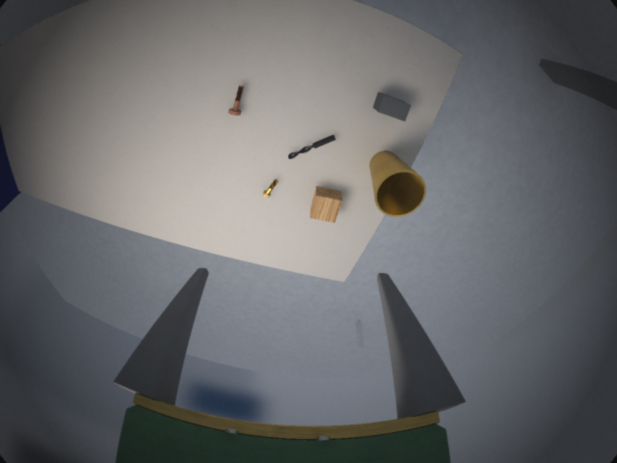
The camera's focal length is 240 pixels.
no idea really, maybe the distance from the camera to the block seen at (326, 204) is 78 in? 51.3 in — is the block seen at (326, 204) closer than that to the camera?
Yes.
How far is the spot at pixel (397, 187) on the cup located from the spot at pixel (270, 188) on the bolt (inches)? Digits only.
8.1
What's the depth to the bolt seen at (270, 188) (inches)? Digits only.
15.3
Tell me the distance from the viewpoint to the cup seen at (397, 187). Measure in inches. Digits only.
13.7
